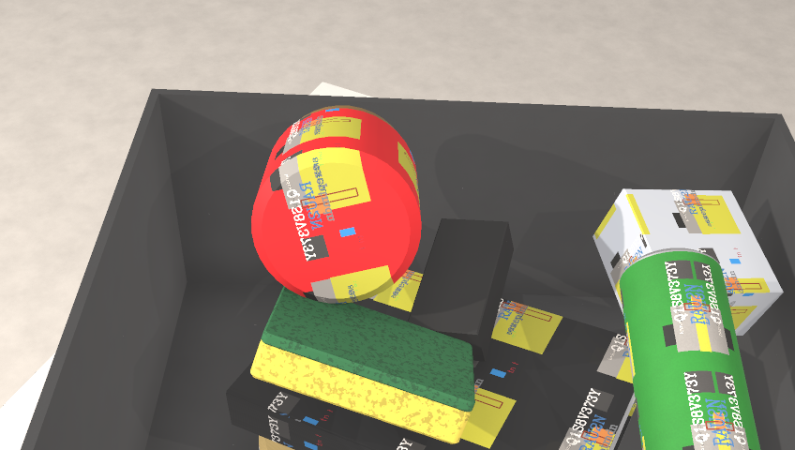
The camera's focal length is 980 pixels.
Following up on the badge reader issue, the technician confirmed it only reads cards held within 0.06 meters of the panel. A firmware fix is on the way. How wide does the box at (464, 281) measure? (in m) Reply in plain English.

I'd put it at 0.05 meters.

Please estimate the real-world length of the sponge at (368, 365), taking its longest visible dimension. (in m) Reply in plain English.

It comes to about 0.11 meters.

